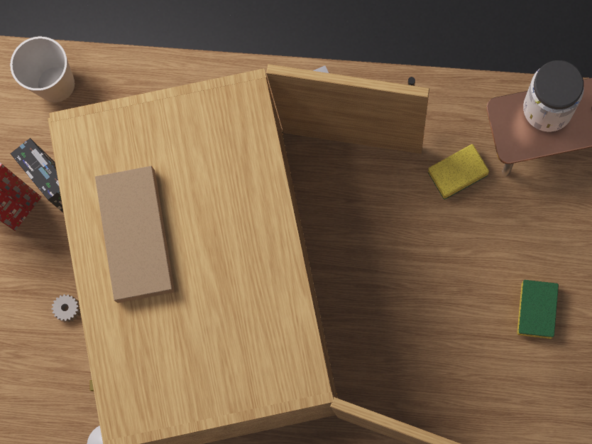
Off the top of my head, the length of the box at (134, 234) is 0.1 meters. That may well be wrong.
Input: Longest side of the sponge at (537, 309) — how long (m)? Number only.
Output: 0.09
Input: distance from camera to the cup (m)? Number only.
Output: 1.88
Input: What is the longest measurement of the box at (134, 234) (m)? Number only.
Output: 0.18
